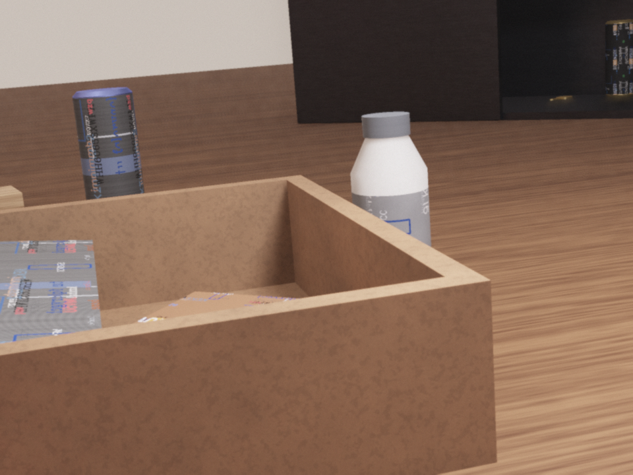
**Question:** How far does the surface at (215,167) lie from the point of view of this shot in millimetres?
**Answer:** About 1227 mm.

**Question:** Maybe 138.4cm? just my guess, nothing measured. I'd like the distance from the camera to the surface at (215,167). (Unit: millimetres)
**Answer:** About 1227 mm.

